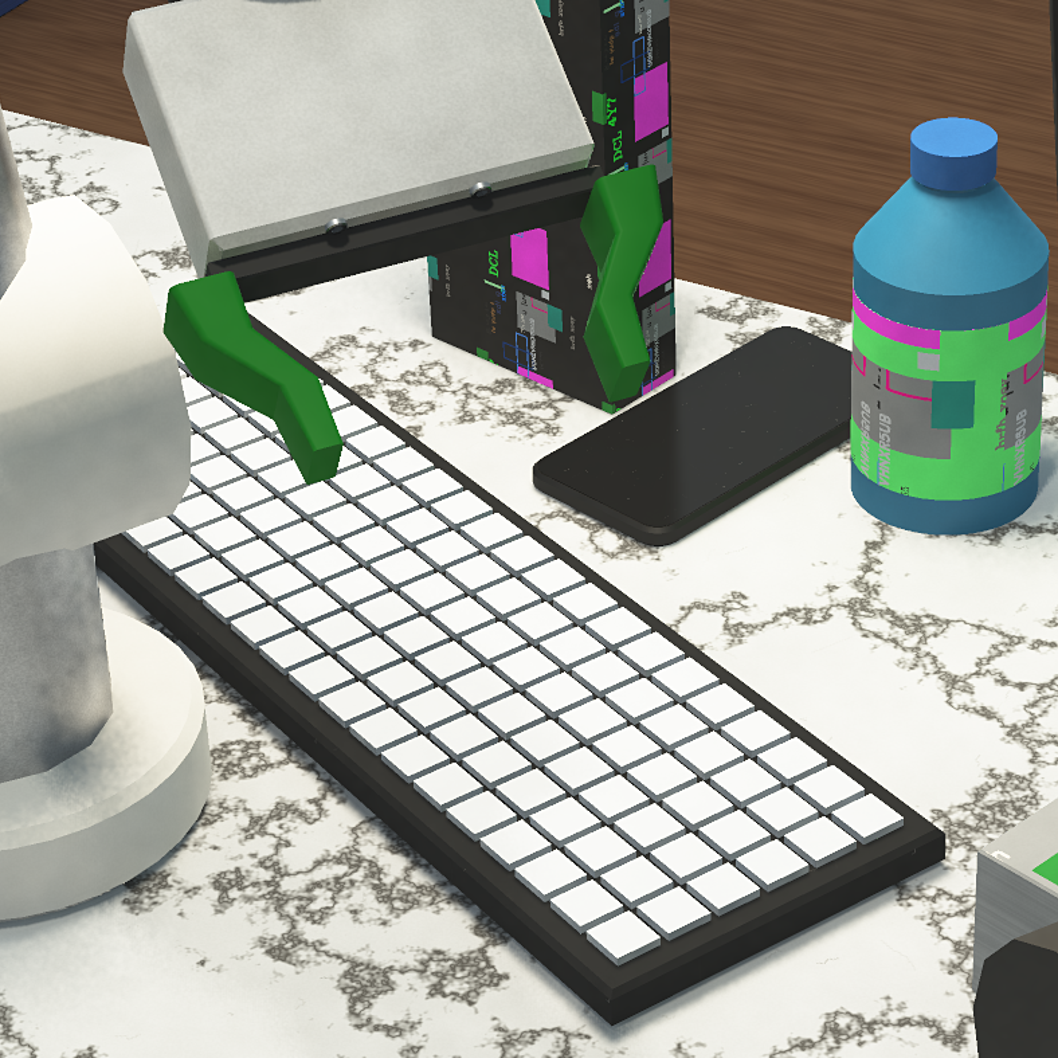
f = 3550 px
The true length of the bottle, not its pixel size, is 15.1 centimeters.
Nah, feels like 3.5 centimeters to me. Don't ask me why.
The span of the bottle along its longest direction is 15.1 centimeters.
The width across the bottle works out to 6.7 centimeters.
